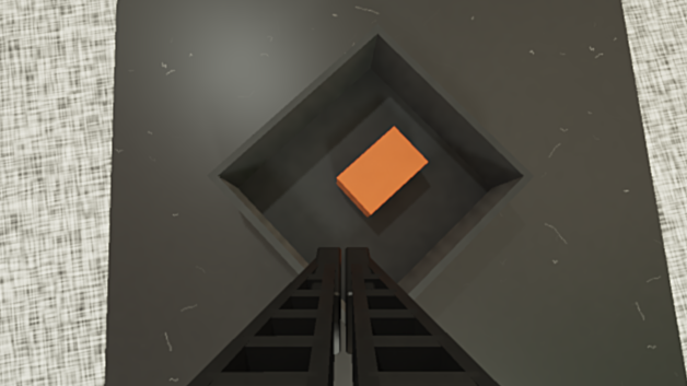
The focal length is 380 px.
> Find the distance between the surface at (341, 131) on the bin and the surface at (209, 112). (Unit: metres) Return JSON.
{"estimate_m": 0.1}
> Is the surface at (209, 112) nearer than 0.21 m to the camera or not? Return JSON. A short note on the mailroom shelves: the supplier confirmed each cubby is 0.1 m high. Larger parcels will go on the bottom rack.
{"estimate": false}
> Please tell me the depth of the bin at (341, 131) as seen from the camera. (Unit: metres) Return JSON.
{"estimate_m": 0.28}
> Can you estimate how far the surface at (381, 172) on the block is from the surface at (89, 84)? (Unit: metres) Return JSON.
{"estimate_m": 0.229}
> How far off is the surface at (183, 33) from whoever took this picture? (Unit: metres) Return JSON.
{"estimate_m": 0.291}
